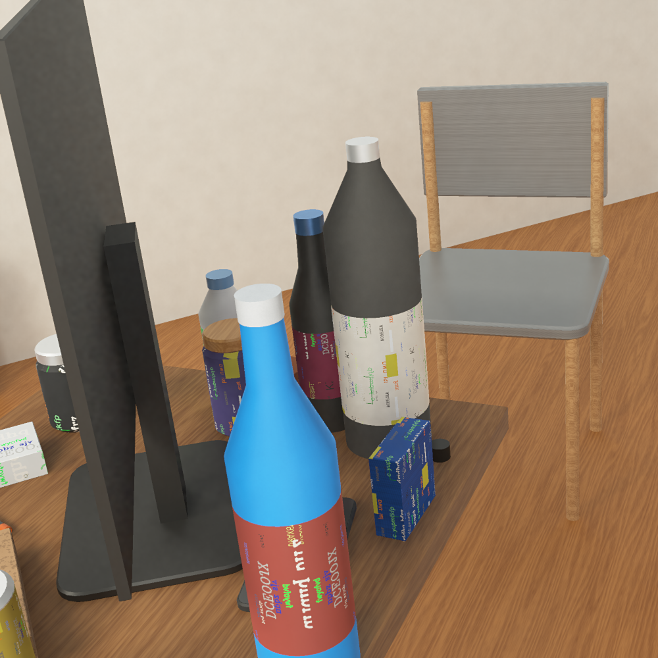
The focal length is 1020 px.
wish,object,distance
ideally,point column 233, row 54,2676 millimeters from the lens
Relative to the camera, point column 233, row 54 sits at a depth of 3212 millimeters.
